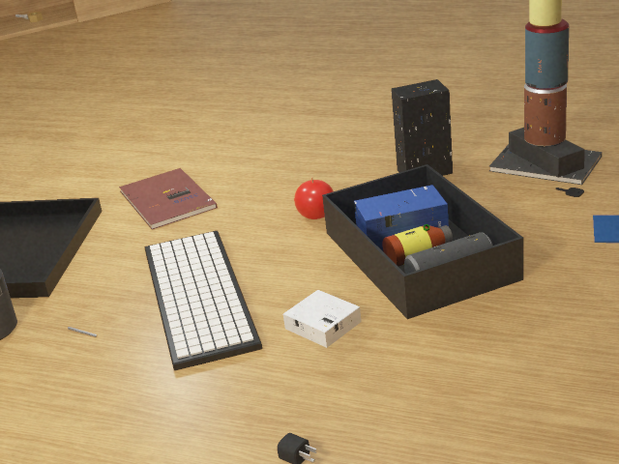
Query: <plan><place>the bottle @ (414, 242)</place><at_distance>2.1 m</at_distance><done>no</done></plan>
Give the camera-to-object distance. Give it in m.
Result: ~1.55 m
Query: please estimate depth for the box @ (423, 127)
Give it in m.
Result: ~1.78 m
